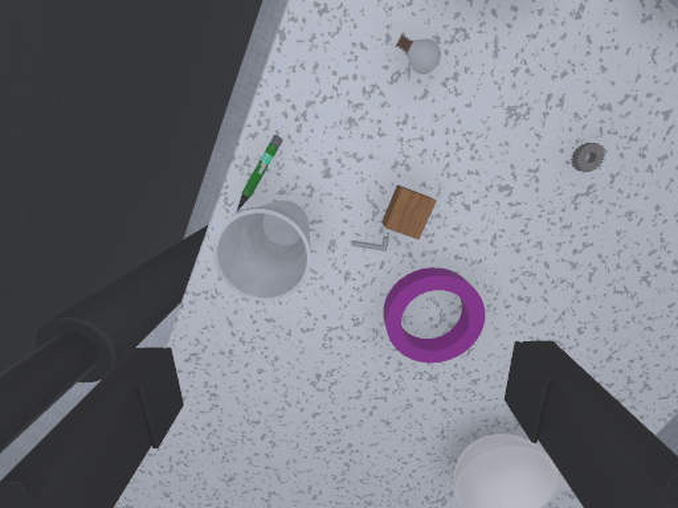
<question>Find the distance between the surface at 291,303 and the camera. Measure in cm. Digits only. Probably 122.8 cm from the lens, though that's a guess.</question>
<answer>37.9</answer>
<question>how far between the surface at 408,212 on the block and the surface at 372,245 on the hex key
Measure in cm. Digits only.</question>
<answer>5.5</answer>
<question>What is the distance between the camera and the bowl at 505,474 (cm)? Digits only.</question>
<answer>45.8</answer>
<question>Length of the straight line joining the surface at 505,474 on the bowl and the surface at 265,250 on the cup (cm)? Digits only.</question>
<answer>46.1</answer>
